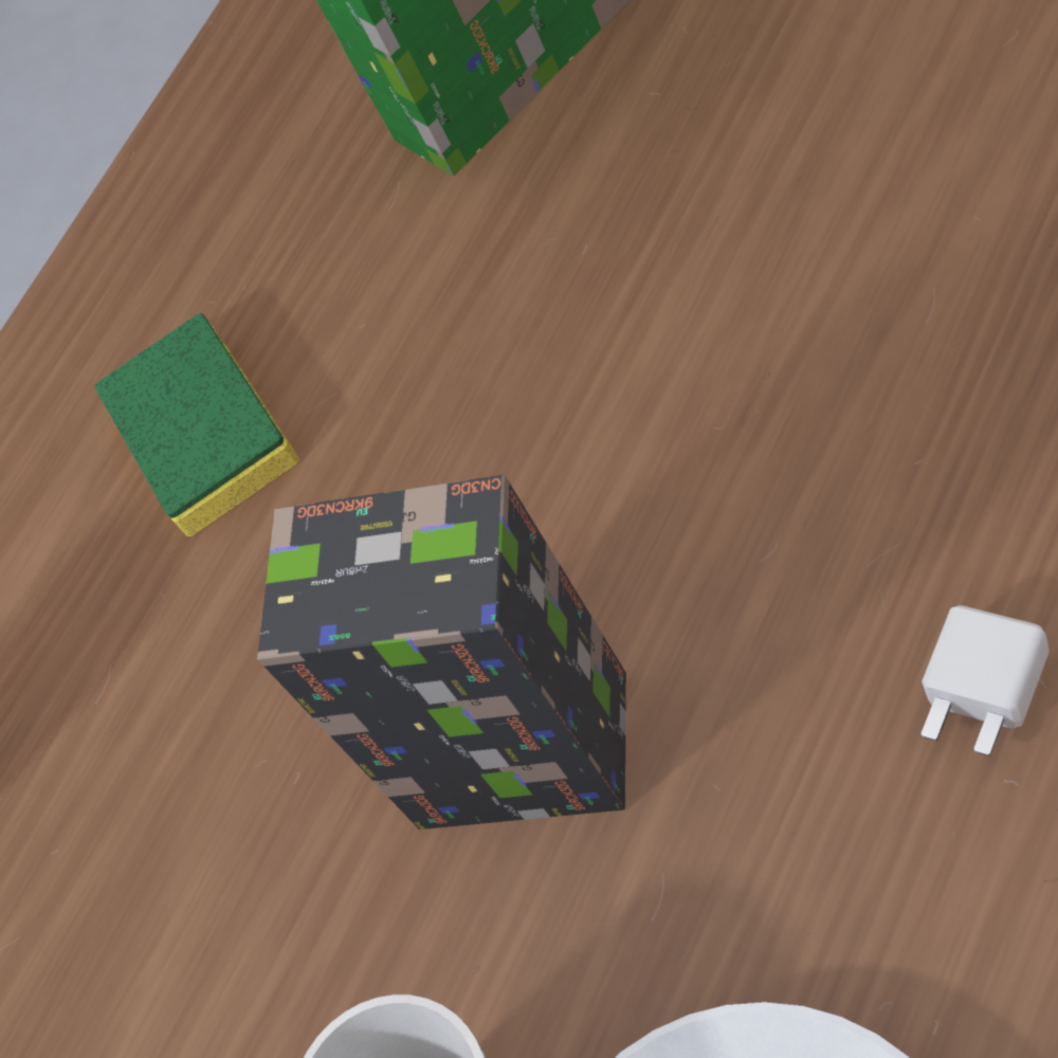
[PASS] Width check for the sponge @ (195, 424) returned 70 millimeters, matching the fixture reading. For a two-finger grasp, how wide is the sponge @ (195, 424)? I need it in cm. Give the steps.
Actual size = 7.0 cm (as stated)
So the width is 7.0 cm.
